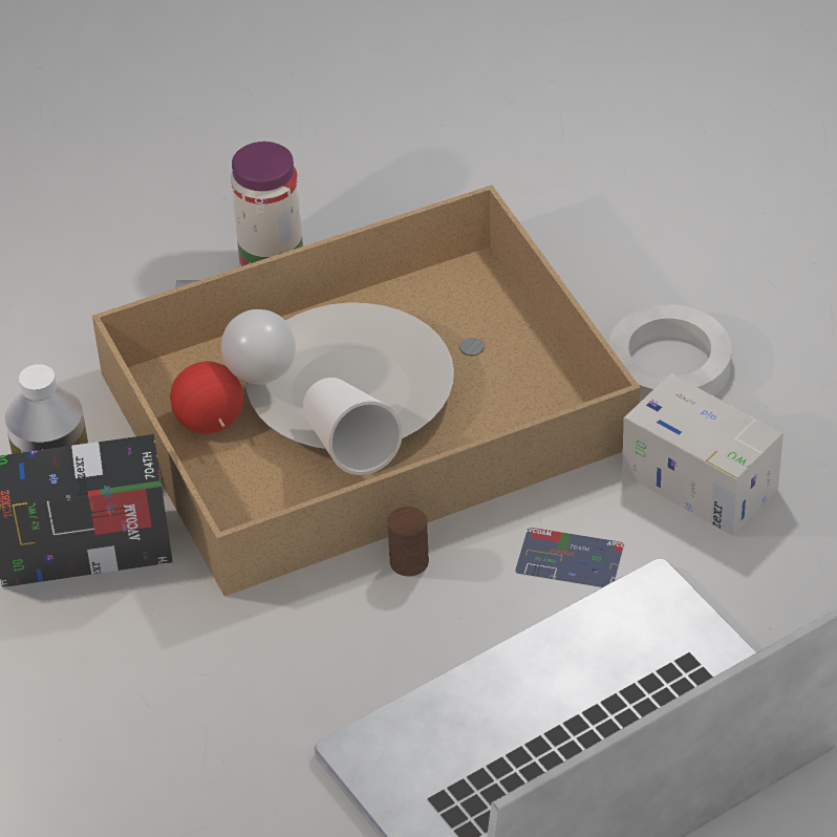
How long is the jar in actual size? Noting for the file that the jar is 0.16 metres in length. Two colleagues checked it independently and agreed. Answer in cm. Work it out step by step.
Real size ~ 16.0 cm (from the question)
There's nothing to calculate: the length is 16.0 cm.
